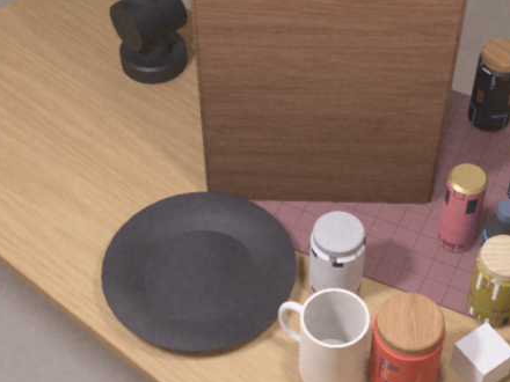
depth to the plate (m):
1.35
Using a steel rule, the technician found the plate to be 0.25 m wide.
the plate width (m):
0.25
